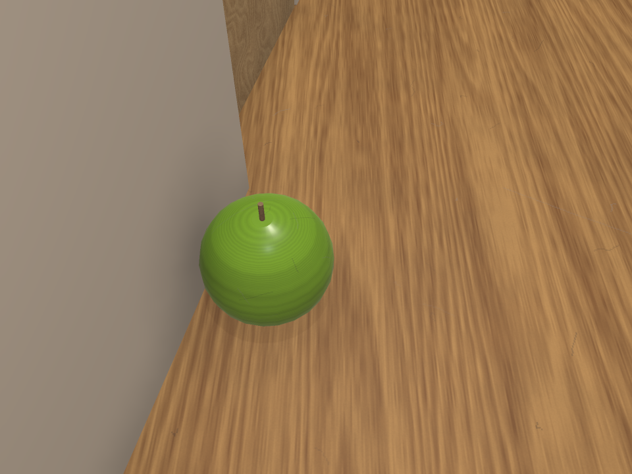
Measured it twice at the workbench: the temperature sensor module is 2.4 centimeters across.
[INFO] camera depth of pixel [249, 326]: 28.3 centimeters
